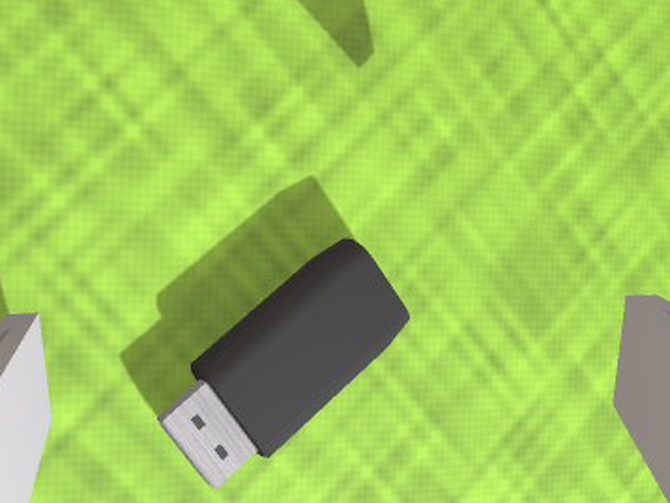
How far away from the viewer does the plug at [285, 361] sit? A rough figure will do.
15 centimetres
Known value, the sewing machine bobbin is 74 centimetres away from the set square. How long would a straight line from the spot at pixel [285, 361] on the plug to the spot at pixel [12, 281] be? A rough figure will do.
4 centimetres
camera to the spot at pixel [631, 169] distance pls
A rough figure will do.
19 centimetres
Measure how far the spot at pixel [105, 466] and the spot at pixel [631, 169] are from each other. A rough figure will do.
11 centimetres
